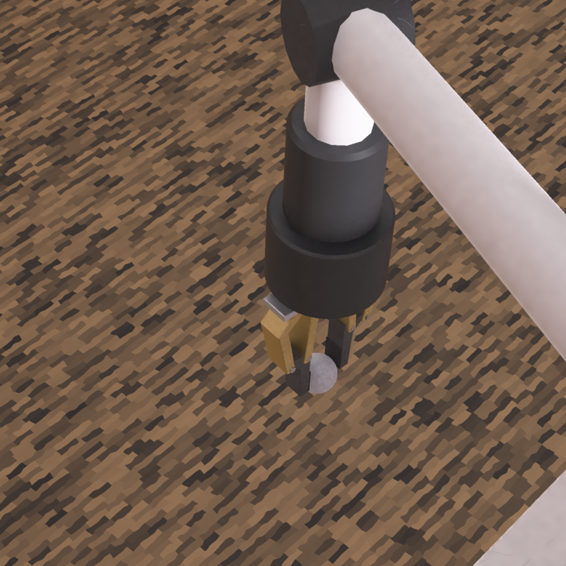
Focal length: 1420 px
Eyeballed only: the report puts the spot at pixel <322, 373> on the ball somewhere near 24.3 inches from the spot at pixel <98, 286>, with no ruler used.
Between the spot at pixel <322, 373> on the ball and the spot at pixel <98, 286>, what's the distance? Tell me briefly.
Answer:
About 57.1 inches.
